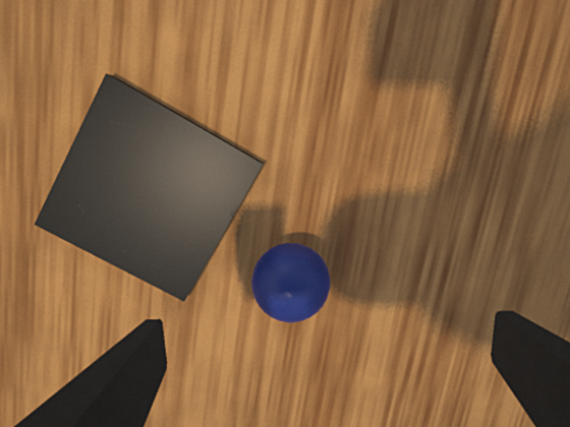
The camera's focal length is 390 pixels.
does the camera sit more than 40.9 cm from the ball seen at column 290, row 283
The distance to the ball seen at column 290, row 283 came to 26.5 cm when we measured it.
Nope

